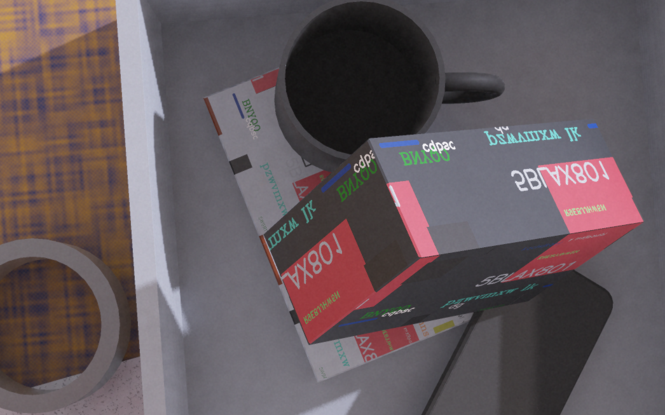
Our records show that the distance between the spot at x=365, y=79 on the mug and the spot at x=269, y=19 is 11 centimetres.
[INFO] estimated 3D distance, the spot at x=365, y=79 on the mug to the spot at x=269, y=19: 11 centimetres
